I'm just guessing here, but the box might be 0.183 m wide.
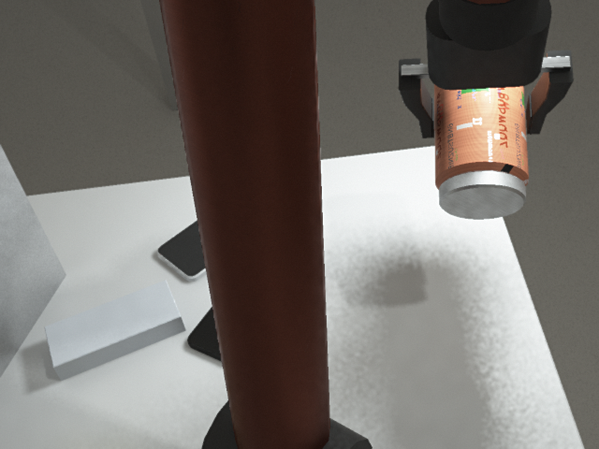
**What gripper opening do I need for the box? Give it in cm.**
6 cm

